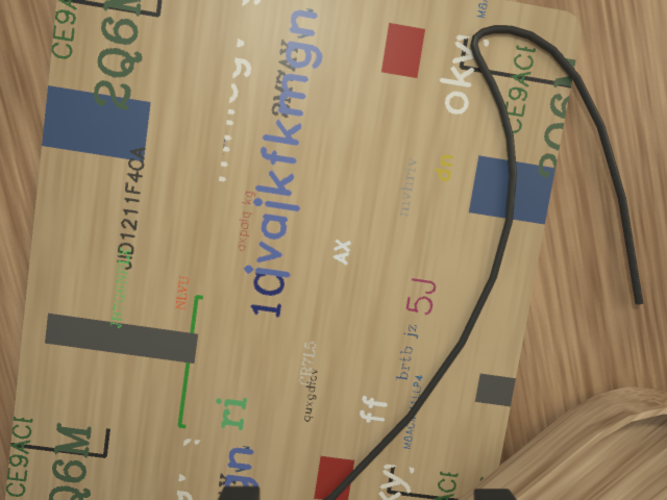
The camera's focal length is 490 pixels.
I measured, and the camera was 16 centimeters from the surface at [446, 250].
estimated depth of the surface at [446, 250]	16 centimeters
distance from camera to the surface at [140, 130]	15 centimeters
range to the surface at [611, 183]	16 centimeters
